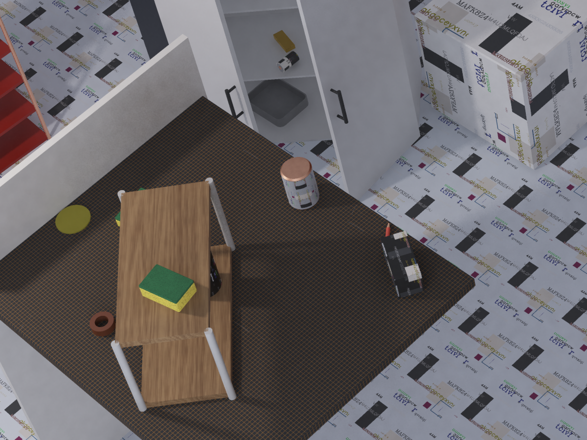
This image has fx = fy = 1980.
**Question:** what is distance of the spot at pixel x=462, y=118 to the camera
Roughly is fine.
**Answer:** 5.8 meters

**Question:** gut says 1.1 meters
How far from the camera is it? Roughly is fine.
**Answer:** 5.8 meters

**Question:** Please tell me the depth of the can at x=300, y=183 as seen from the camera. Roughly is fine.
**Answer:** 4.5 meters

